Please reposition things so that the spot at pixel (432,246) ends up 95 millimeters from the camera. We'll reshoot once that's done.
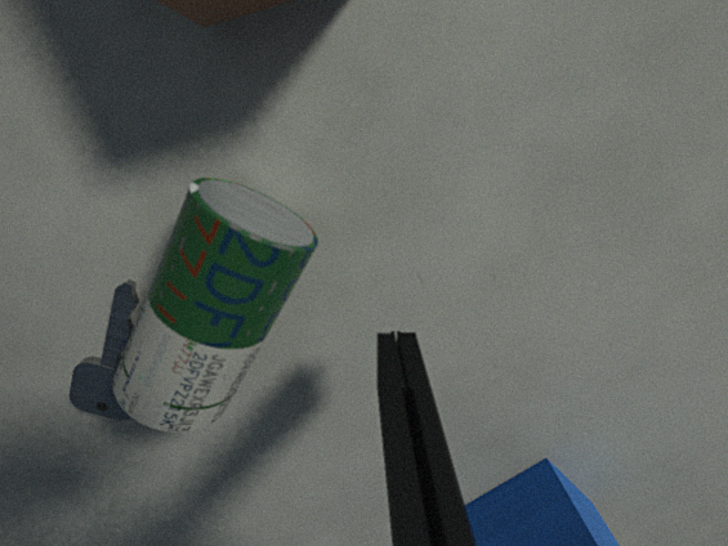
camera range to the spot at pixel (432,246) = 116 millimeters
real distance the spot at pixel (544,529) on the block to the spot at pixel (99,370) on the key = 164 millimeters
